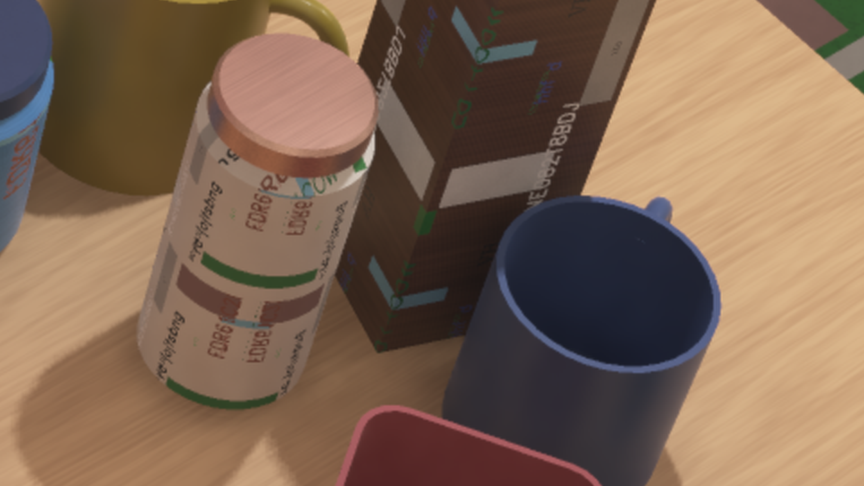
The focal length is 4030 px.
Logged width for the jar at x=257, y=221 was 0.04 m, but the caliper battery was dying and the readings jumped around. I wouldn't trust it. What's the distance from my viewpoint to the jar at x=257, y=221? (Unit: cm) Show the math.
Real size ≈ 6.4 cm
Endpoints: (173, 198), (342, 245)
Size in pixels = √((342 - 173)² + (245 - 198)²) = 175 px
Depth = focal length · real size / size in pixels = 4030 · 6.4 / 175 = 147.4 cm
